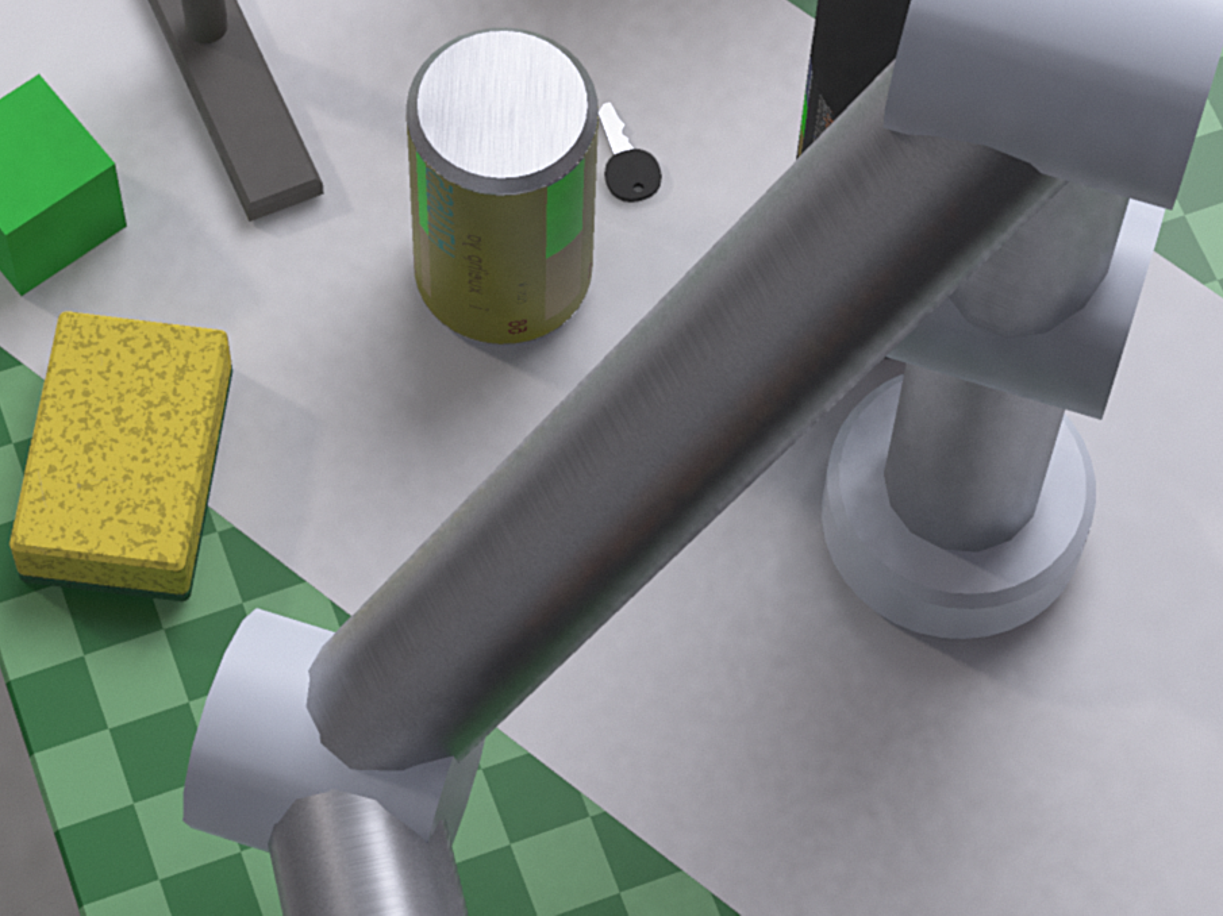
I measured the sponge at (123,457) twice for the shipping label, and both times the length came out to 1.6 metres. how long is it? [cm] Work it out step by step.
1.6 metres can't be right, so I'll go by the picture.
Distance from the camera: about 134.4 cm
Endpoints: (96, 591), (147, 321)
Size in pixels = sqrt((147 - 96)^2 + (591 - 321)^2) = 275 px
Focal length: about 3790 px
Actual size = distance from the camera * size in pixels / focal length = 134.4 * 275 / 3790 = 9.8 cm
